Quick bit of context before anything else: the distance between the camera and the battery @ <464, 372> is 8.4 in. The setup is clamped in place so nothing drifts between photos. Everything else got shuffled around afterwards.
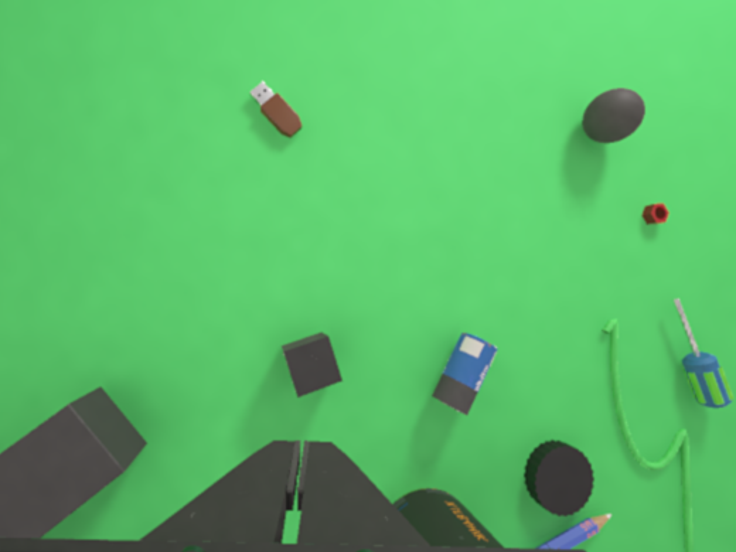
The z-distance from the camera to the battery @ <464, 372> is 8.4 in.
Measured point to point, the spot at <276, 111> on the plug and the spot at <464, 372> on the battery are 7 in apart.
